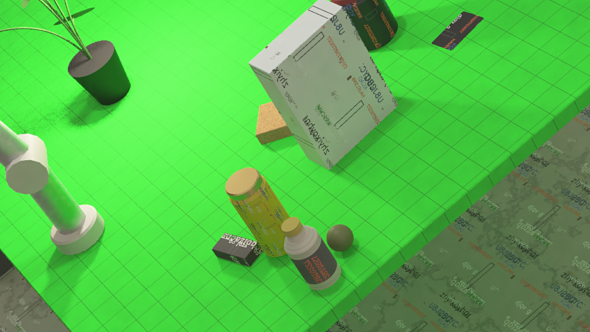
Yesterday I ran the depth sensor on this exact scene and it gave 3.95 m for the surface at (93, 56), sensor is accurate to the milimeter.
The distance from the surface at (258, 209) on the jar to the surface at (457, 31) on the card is 0.65 m.
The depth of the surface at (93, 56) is 3.95 m.
